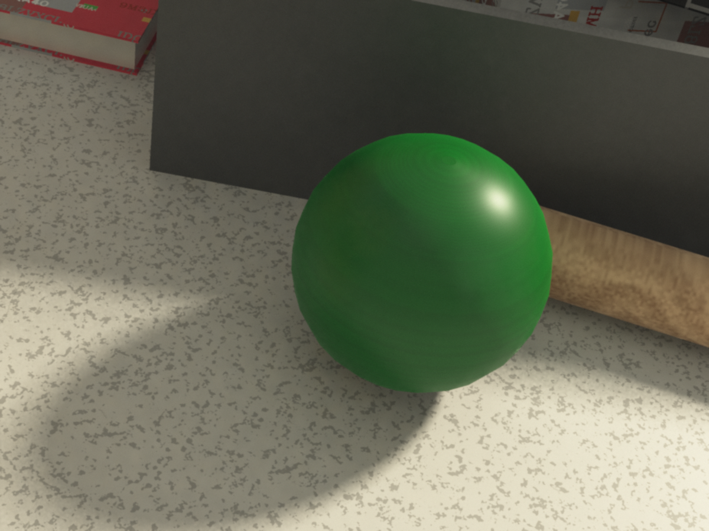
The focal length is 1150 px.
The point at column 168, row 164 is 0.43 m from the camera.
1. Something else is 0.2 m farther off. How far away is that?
That comes to 0.63 m.
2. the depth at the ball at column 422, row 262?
That's 0.317 m.
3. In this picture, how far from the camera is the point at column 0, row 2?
0.469 m.
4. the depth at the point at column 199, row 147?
The camera is 0.423 m from the point at column 199, row 147.
